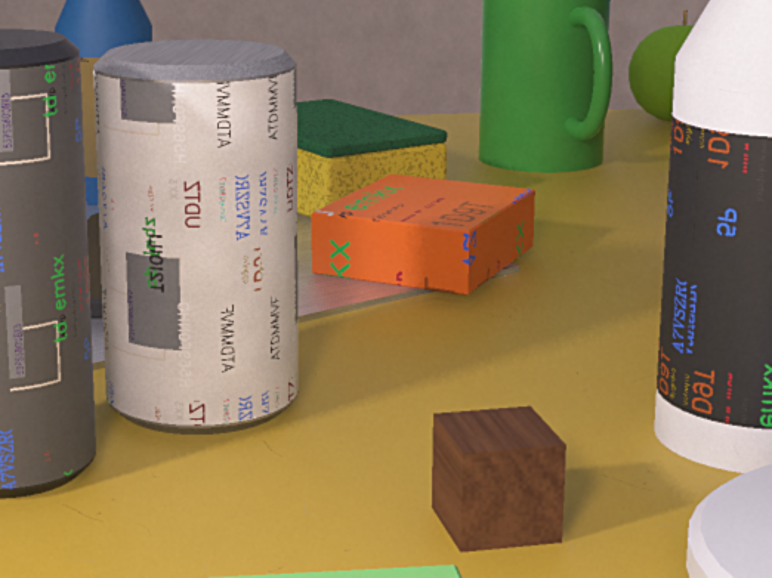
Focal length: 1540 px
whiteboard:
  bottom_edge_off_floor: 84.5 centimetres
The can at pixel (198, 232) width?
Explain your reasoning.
Depth ≈ 50.3 cm
Edges: (100, 237), (295, 236)
Size in the image = √((295 − 100)² + (237 − 236)²) = 195 px
Real size = depth × size in the image ÷ focal length = 50.3 × 195 ÷ 1540 = 6.4 cm
